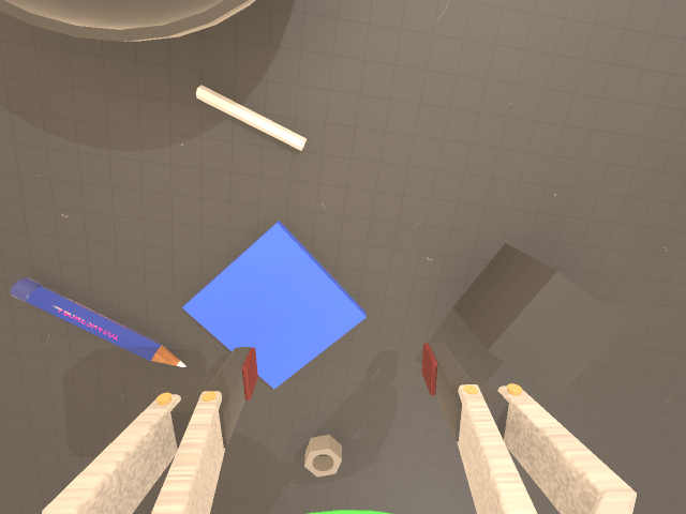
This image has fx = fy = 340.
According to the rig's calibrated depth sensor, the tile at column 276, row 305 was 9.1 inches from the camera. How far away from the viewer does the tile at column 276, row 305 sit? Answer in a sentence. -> Measured from the camera, the tile at column 276, row 305 is 9.1 inches away.
